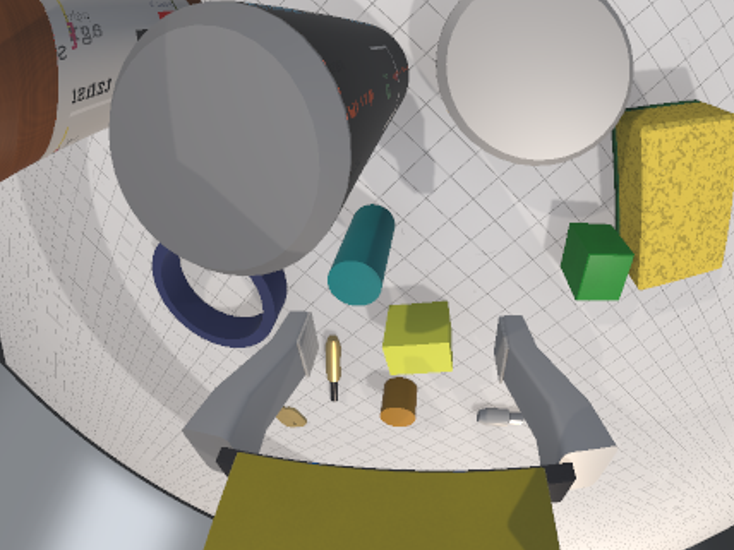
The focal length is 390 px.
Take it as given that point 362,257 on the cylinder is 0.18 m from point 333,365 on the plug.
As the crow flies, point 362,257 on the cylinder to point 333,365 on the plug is 0.18 m.
